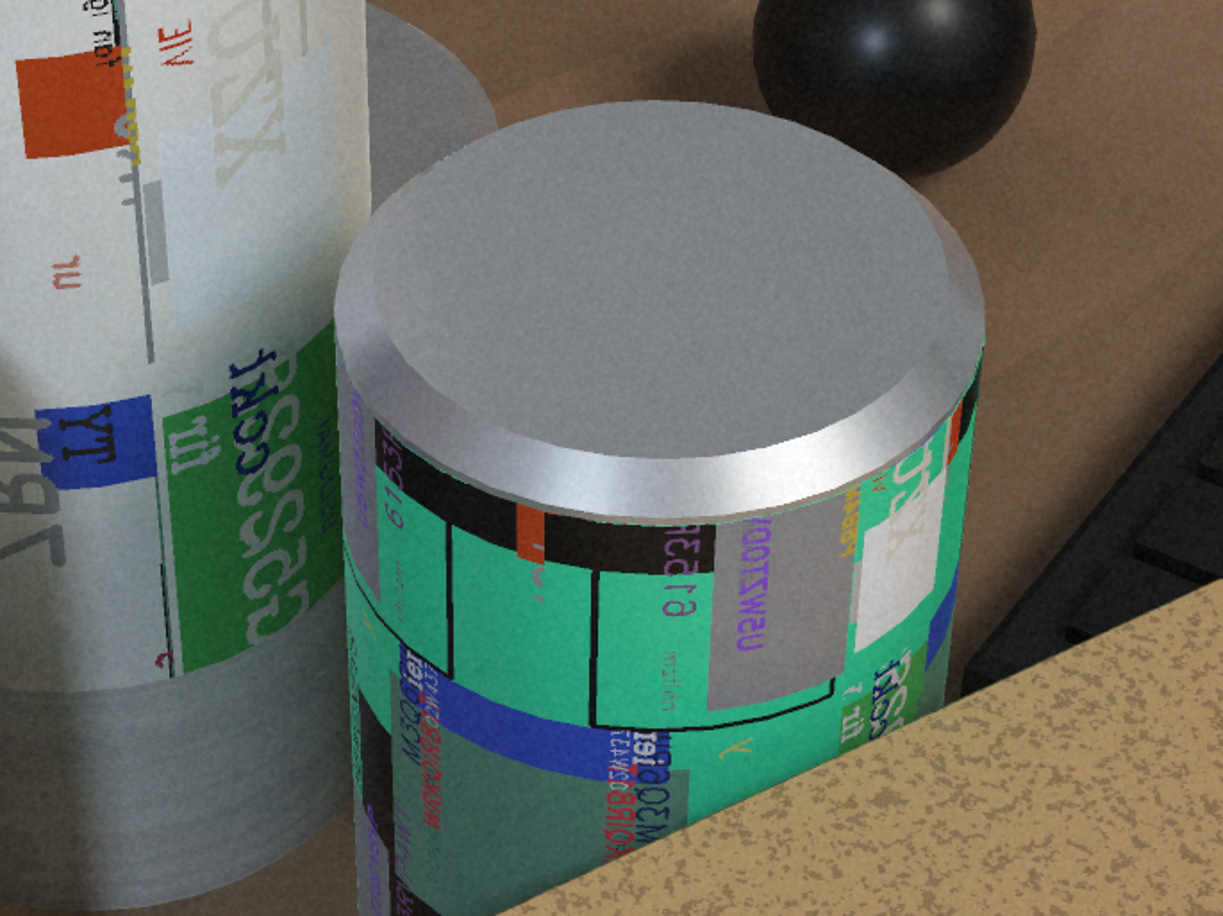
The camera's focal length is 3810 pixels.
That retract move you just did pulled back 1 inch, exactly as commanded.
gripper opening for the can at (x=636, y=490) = 2.5 inches
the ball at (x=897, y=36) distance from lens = 22.1 inches
